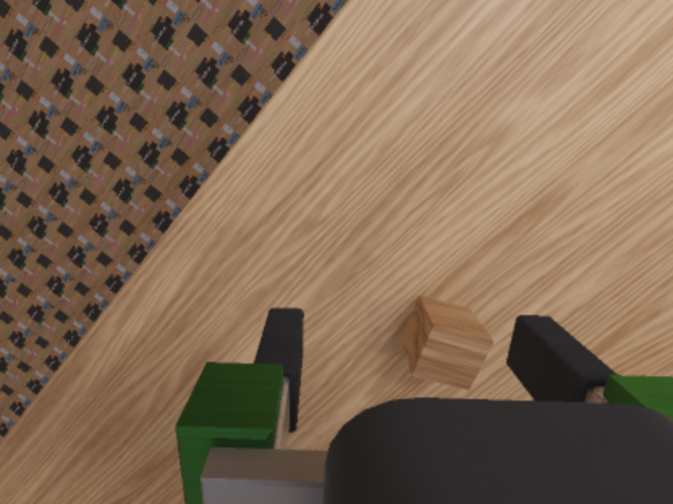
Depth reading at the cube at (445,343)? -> 208 millimeters
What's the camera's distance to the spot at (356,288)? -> 237 millimeters
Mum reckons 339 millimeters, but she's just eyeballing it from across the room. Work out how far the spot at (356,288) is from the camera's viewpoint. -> 237 millimeters
